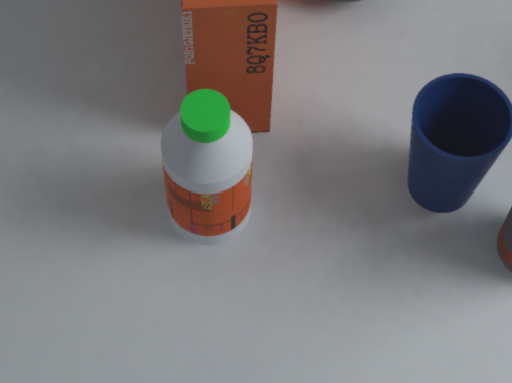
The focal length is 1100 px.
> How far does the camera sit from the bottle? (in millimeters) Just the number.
669
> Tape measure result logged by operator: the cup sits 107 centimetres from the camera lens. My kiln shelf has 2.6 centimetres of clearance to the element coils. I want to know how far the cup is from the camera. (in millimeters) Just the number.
1070
